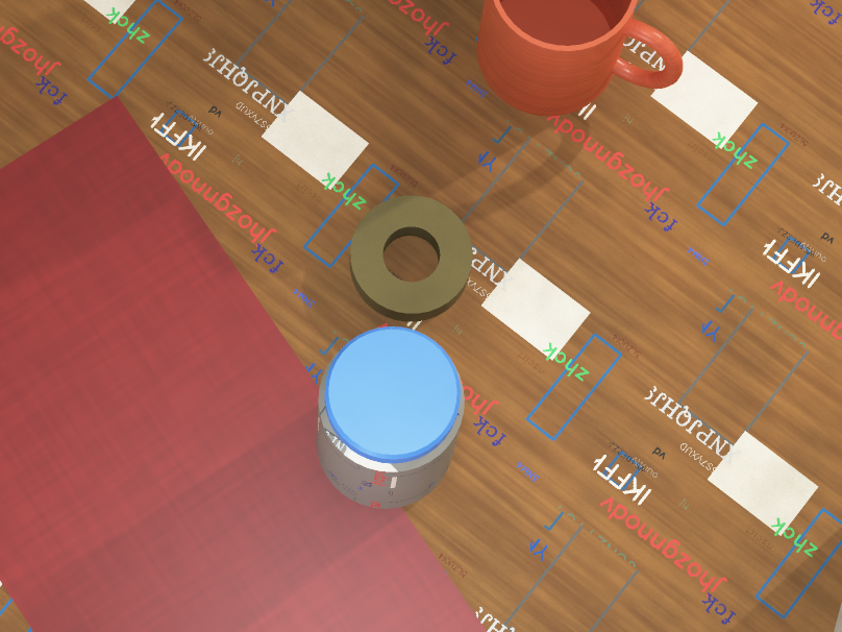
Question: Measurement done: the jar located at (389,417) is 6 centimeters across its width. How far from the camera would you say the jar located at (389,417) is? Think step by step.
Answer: Real size = 6.0 cm, as given
Endpoints: (318, 411), (459, 423)
Apparent size = sqrt((459 - 318)^2 + (423 - 411)^2) = 142 px
Focal length: about 3150 px
Depth = focal length * real size / apparent size = 3150 * 6.0 / 142 = 133.1 cm
